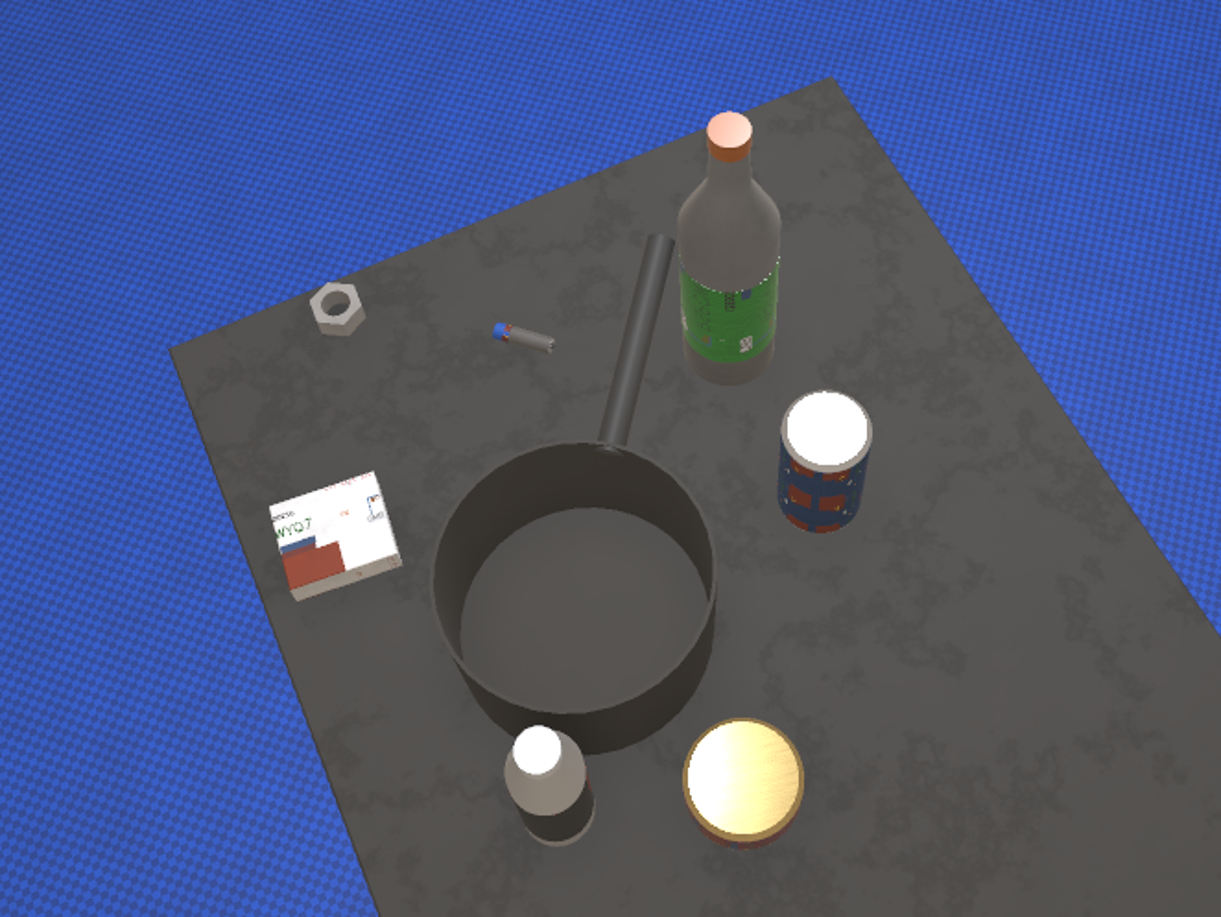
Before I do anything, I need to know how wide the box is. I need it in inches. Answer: 3.3
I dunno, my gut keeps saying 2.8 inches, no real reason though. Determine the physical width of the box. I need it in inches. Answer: 3.3
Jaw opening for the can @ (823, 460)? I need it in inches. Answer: 2.5
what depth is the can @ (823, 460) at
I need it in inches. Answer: 45.5
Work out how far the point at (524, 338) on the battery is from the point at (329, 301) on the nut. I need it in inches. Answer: 6.8
